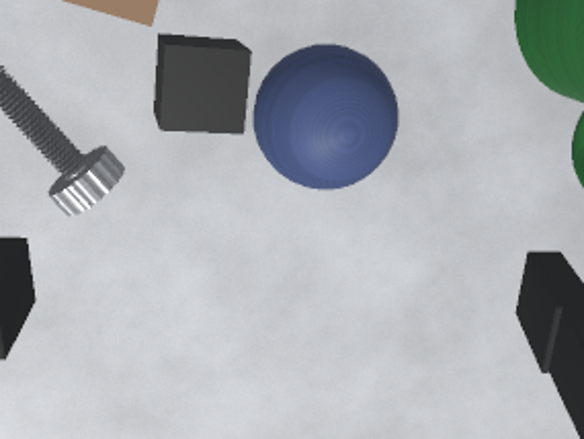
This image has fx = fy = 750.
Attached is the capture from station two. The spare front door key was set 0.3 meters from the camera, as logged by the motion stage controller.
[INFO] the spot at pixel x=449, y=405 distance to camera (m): 0.395
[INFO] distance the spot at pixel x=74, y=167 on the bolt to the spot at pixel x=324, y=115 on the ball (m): 0.098
